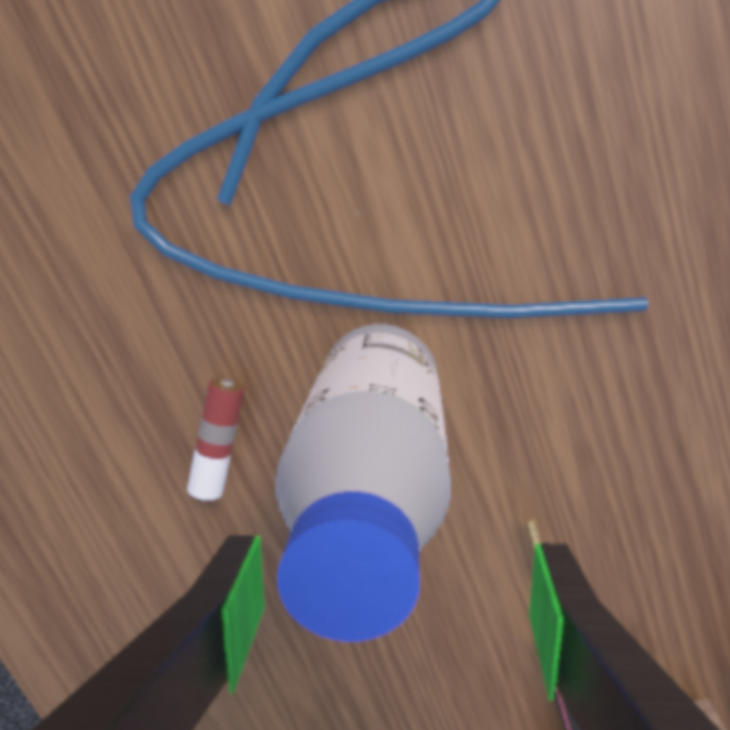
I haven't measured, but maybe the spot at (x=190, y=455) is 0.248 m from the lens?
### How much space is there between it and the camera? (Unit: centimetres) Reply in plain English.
I'd say 28.5 centimeters.

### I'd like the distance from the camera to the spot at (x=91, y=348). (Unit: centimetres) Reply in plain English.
27.4 centimeters from the camera.

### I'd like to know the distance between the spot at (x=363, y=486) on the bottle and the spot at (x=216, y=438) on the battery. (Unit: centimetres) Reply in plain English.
Roughly 13.2 centimeters.

